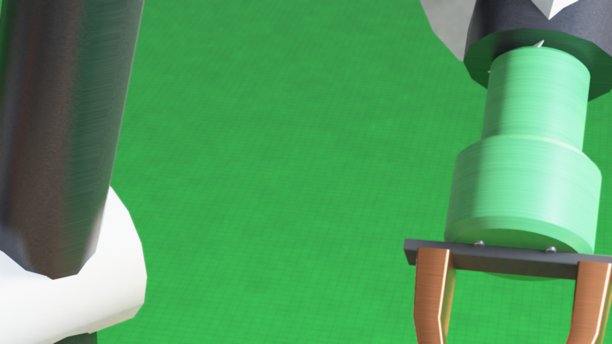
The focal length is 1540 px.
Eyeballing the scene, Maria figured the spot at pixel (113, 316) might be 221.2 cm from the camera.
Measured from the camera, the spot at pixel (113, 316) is 101.5 cm away.
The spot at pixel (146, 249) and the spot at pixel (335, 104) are 74.2 cm apart.
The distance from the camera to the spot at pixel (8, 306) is 95.2 cm.
